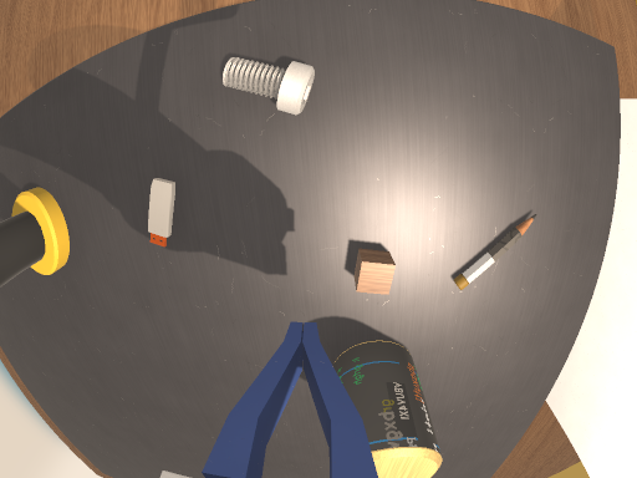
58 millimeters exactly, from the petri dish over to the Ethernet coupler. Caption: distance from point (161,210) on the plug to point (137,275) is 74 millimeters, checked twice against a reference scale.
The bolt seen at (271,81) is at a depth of 146 millimeters.
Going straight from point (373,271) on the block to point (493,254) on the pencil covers 96 millimeters.
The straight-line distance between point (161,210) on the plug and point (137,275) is 74 millimeters.
